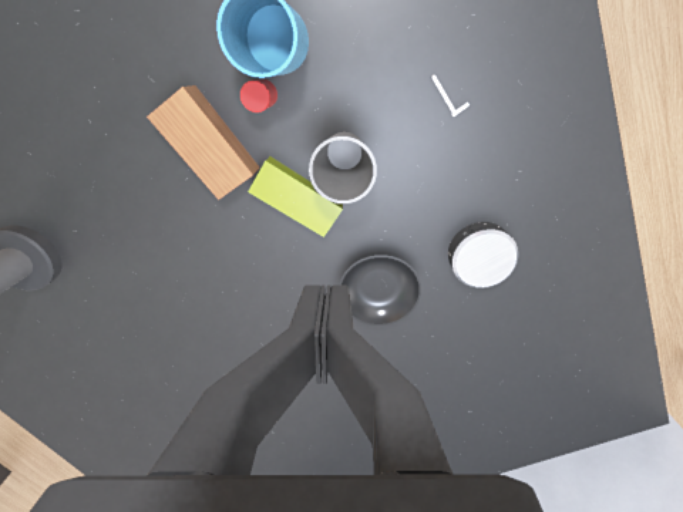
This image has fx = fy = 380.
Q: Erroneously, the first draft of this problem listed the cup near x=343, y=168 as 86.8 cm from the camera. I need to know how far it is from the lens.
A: About 46.5 cm.
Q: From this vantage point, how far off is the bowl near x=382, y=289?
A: About 54.1 cm.
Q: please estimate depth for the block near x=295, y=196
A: About 46 cm.
